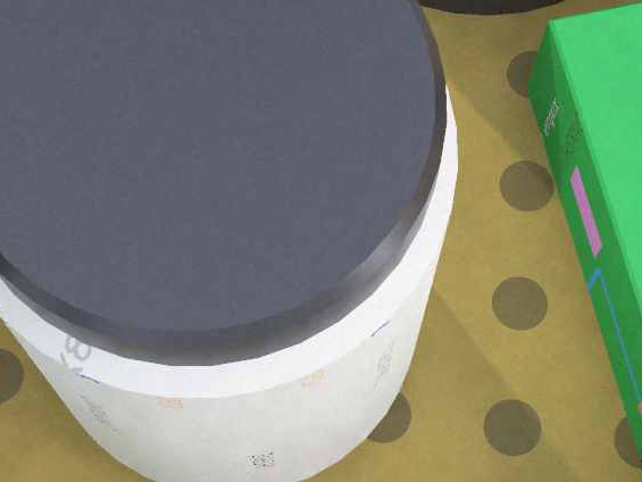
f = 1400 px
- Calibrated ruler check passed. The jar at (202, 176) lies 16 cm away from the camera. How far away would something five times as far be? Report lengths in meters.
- 0.8 metres
